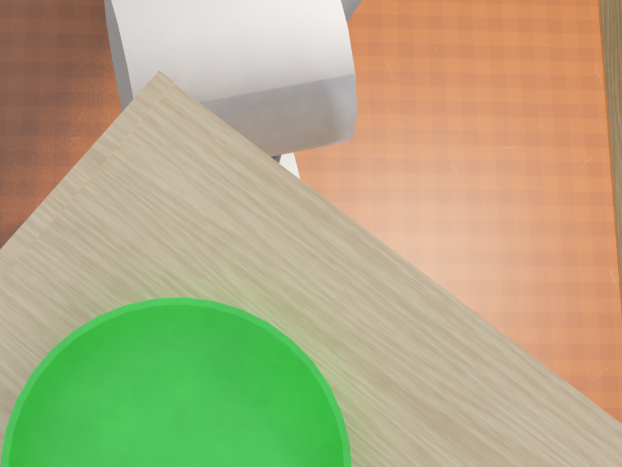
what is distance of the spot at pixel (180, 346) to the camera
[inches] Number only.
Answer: 26
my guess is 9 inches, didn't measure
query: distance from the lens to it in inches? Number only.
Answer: 26
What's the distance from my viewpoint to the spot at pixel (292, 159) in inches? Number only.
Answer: 42
